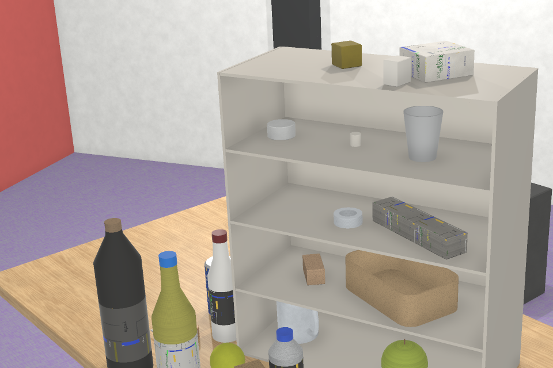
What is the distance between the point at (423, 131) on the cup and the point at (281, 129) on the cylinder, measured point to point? Around 0.28 meters.
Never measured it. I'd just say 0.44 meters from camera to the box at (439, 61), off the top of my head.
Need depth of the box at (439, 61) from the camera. Around 1.4 meters.
